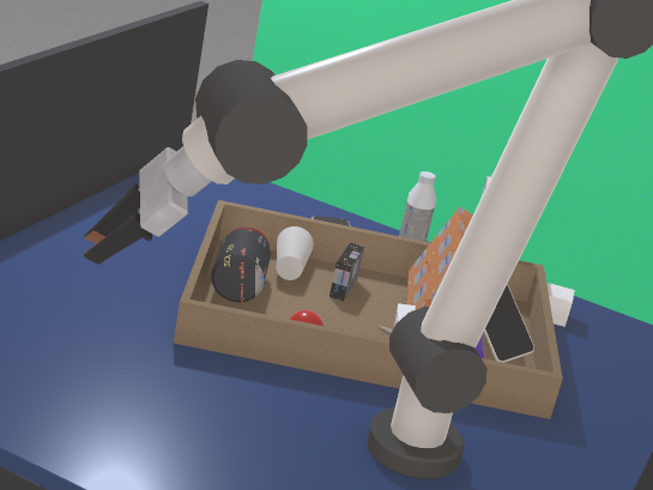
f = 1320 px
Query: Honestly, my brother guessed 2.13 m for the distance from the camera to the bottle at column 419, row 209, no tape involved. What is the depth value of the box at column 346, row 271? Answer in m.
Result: 2.26
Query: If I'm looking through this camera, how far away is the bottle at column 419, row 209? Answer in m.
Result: 2.49
